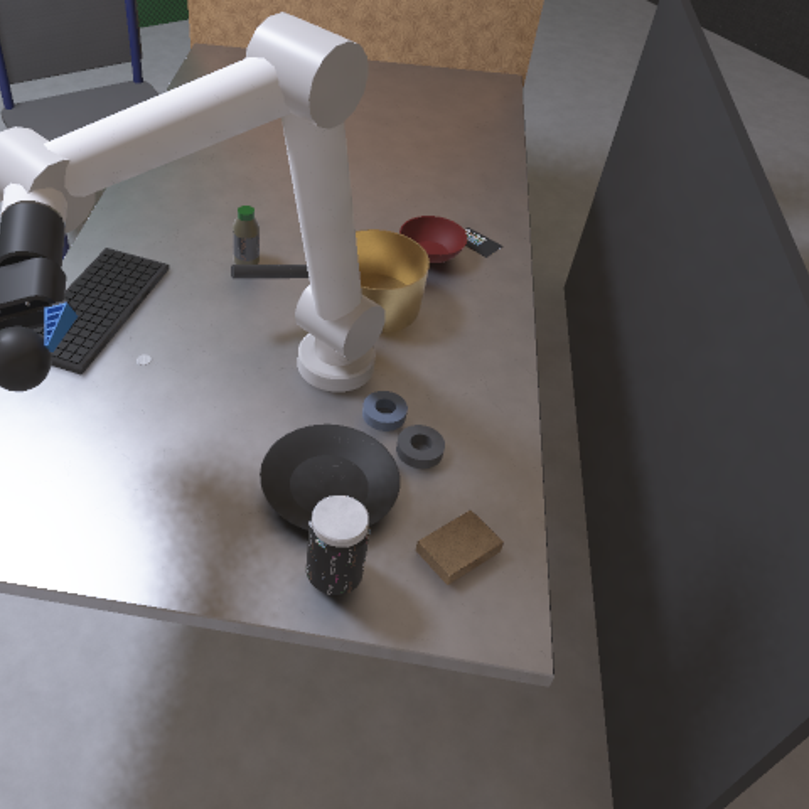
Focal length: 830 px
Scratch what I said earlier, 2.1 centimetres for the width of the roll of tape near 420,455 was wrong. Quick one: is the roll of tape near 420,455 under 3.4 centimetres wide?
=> no
